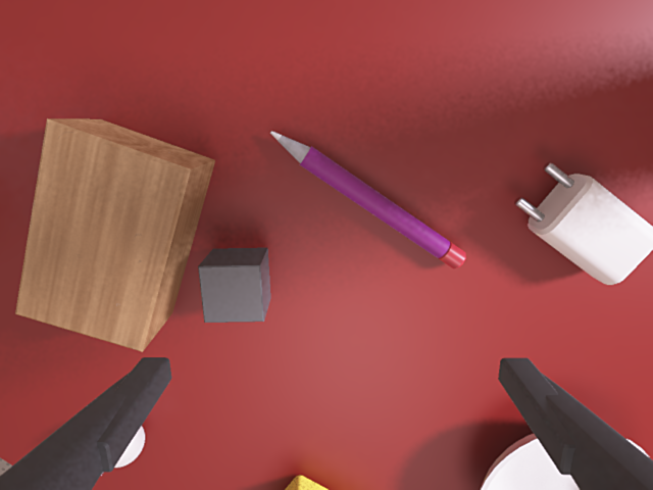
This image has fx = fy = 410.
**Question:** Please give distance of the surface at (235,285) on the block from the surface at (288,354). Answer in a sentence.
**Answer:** A string stretched from the surface at (235,285) on the block to the surface at (288,354) would measure 0.061 m.

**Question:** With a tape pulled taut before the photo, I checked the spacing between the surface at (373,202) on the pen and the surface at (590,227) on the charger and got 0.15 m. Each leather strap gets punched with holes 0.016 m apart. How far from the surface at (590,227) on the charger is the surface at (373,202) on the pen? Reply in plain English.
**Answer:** Straight-line distance, the surface at (373,202) on the pen to the surface at (590,227) on the charger: 0.15 m.

